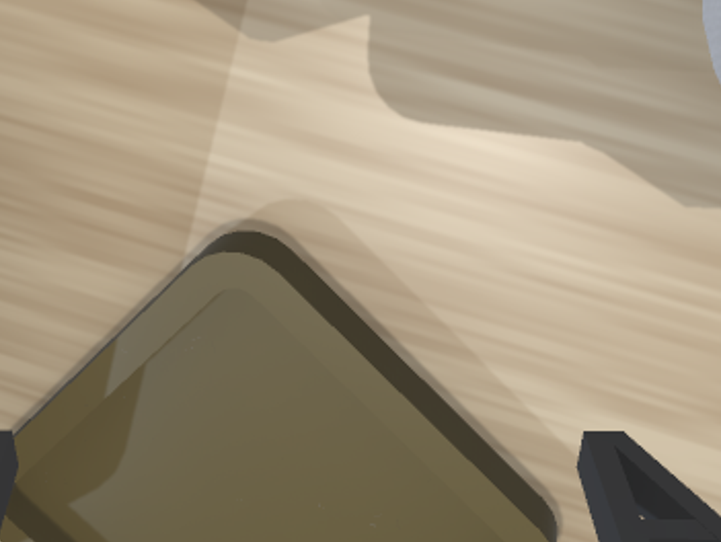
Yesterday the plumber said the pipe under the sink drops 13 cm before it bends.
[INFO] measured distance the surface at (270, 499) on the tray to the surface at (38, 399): 5.9 cm
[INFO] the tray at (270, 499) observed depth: 24.7 cm
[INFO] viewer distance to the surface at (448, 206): 21.5 cm
